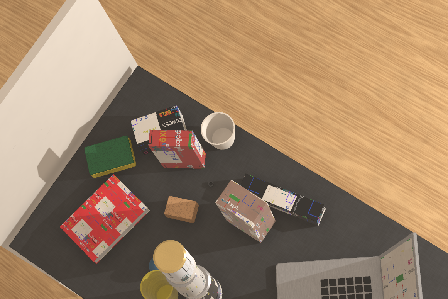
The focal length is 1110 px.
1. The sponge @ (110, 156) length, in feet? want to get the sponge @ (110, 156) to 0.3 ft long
0.4 ft, roughly.
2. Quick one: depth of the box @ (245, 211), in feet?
Depth: 7.9 ft.
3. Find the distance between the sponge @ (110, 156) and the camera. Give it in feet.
8.6 ft or so.
